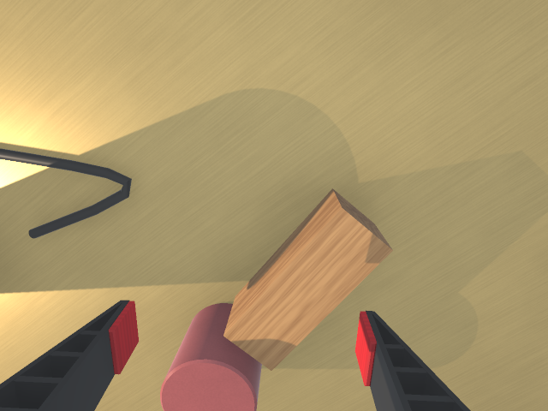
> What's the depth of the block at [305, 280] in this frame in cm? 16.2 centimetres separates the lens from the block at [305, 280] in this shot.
16.2 cm.
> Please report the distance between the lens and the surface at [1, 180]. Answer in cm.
19.6 cm.
